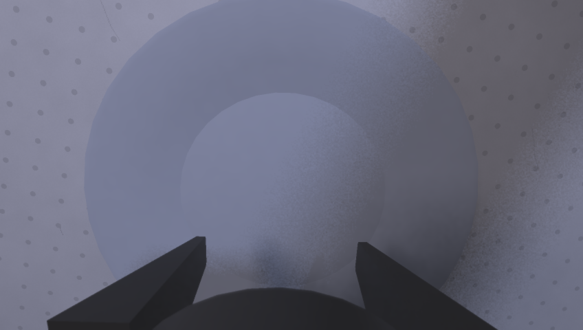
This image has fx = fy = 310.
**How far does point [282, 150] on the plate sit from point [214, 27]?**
3 in

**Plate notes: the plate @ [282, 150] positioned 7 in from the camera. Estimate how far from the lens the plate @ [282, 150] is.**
7 in

